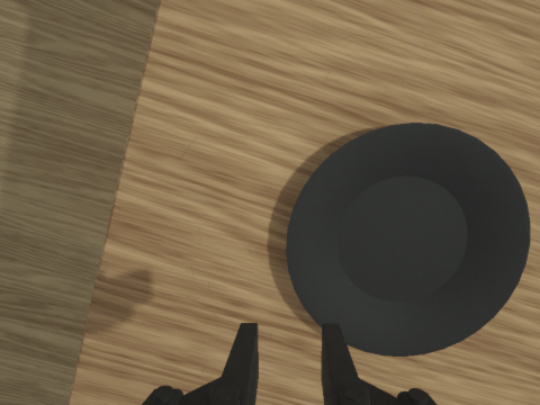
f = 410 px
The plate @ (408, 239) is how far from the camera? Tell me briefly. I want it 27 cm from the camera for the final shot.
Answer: It's 26.5 cm away.
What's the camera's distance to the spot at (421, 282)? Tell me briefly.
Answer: Approximately 27.2 cm.
